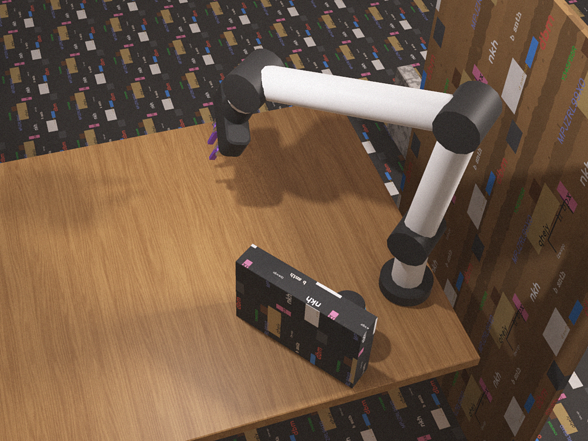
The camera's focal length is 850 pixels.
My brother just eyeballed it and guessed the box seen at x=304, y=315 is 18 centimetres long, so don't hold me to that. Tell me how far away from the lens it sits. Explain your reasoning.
Physical size ≈ 29.6 cm
Endpoints: (235, 272), (369, 355)
Apparent size = √((369 - 235)² + (355 - 272)²) = 158 px
Distance from the camera = focal length × physical size / apparent size = 850 × 29.6 / 158 = 159.2 cm
